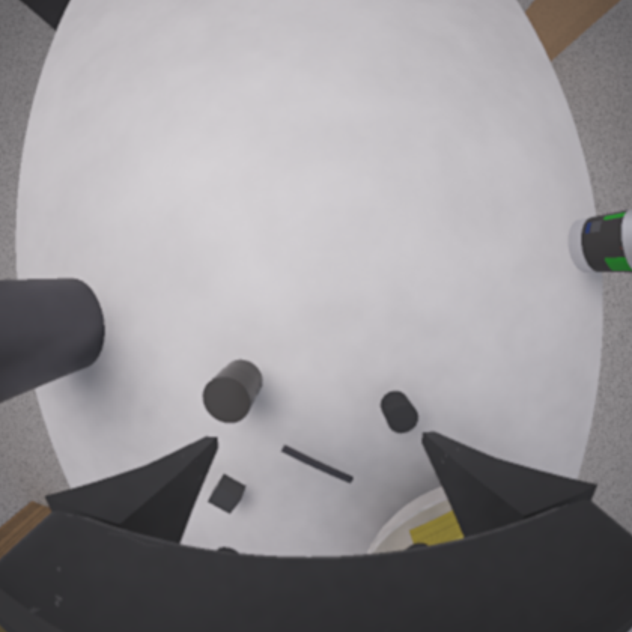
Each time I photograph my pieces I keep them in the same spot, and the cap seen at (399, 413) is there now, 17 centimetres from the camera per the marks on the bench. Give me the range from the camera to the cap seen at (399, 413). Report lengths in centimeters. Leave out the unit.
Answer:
17
